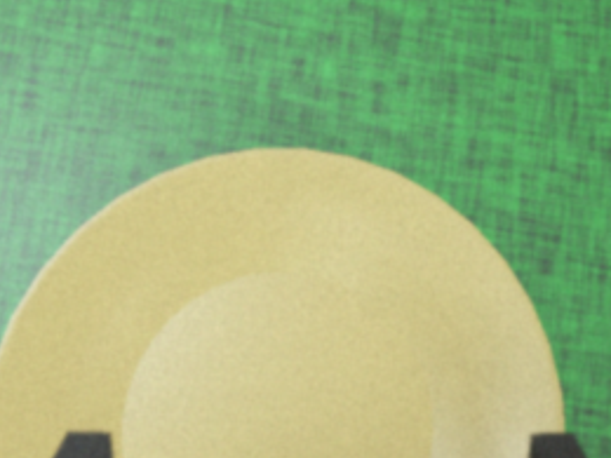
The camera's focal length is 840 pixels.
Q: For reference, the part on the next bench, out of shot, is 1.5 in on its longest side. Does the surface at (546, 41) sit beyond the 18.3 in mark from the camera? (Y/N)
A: N.
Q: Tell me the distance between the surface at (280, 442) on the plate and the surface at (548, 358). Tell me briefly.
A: My estimate is 3.9 in.
